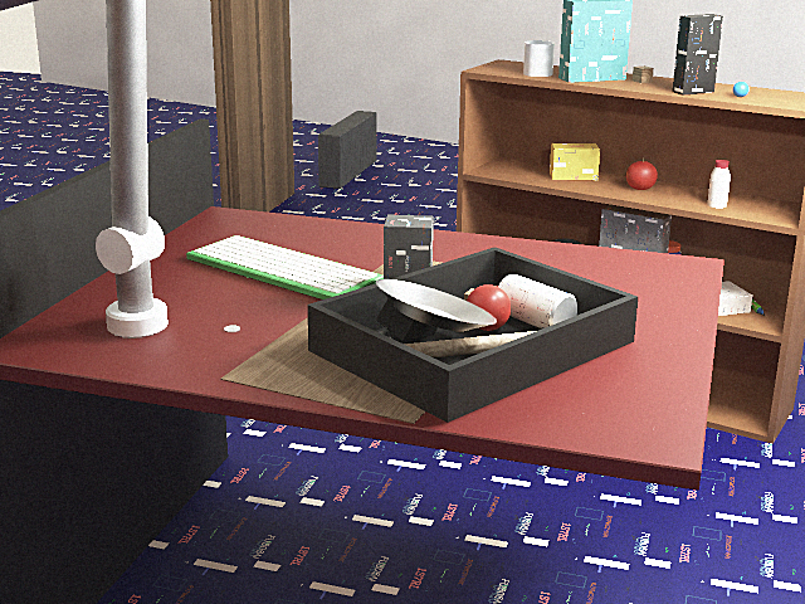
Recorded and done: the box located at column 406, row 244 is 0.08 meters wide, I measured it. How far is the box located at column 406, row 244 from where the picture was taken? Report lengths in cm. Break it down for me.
True span = 8.0 cm (given)
Endpoints: (384, 247), (432, 247)
Span in pixels = 432 − 384 = 48 px
Focal length ≈ 1110 px
Distance from the camera = focal length × true span / span in pixels = 1110 × 8.0 / 48 = 185.0 cm
